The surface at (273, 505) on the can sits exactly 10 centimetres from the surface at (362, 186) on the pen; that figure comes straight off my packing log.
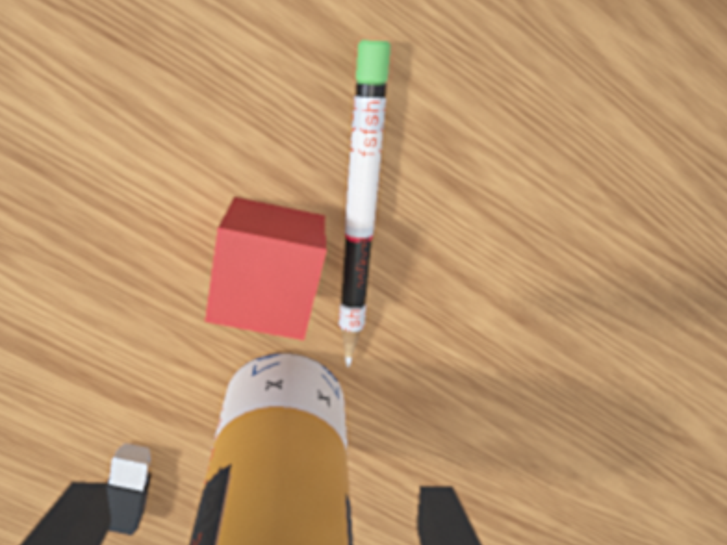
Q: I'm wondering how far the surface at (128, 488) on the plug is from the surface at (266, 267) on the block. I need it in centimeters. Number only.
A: 13.8
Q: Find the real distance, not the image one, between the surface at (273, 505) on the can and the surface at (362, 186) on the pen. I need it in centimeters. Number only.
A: 10
